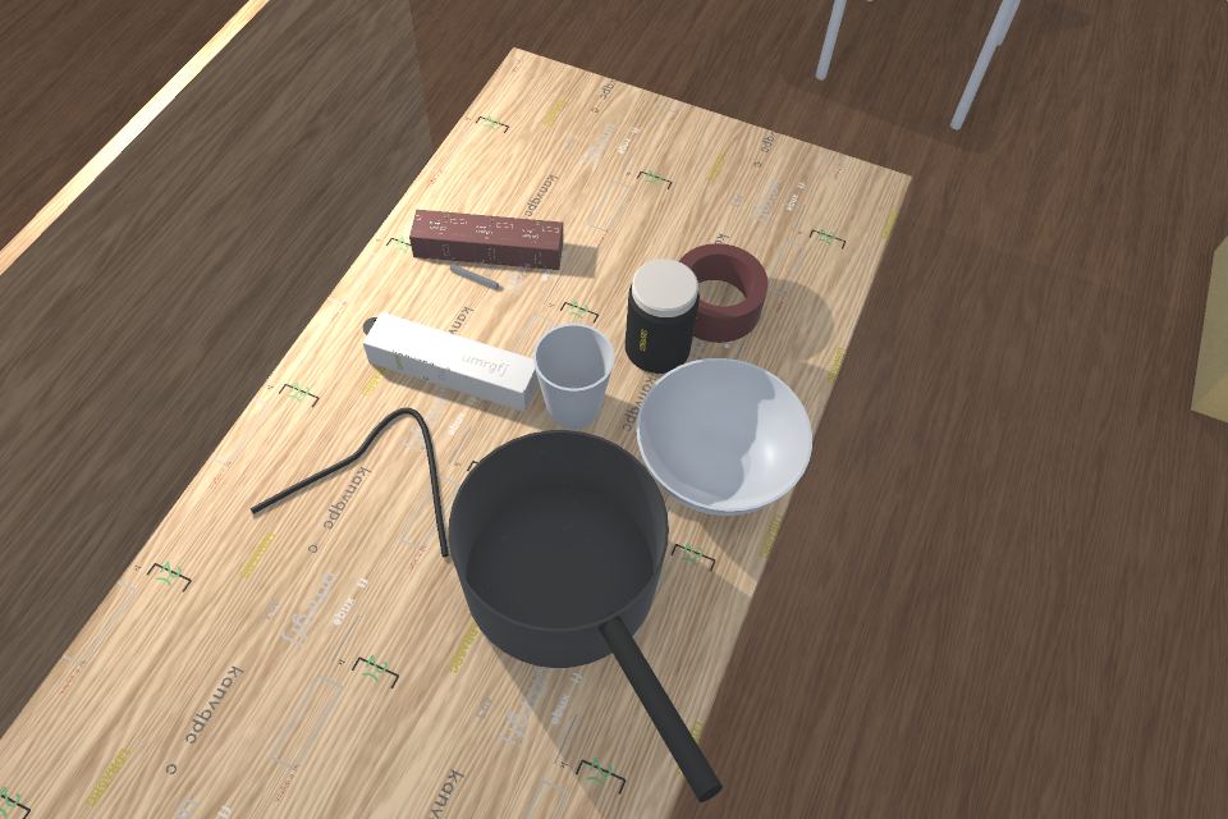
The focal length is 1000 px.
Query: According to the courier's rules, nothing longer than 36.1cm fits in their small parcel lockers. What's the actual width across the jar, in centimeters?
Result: Roughly 7.3 cm
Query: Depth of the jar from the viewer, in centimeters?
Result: Roughly 104 cm
